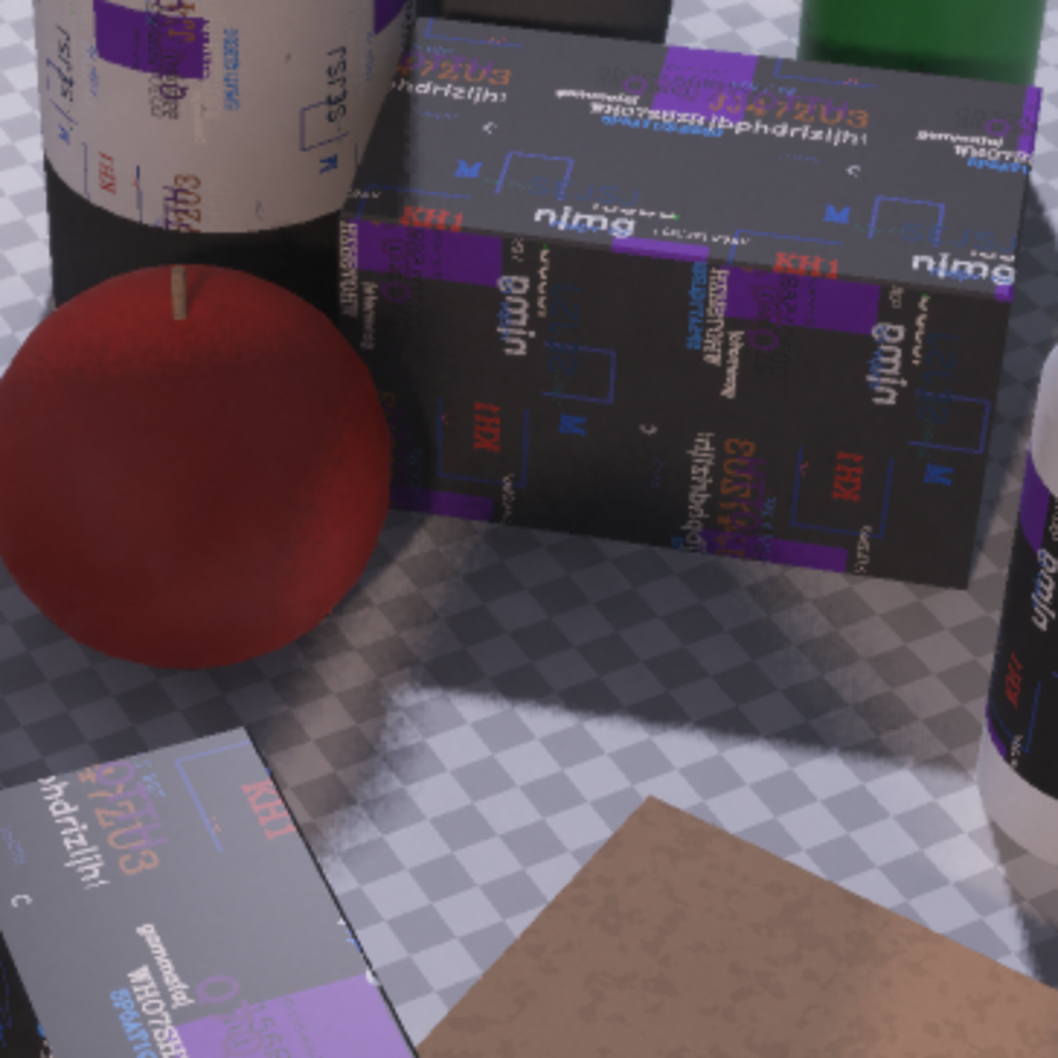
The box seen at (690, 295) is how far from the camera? The box seen at (690, 295) sits 65 cm from the camera.
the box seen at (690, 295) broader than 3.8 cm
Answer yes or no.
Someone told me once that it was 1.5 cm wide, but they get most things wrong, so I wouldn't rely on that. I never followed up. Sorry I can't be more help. yes
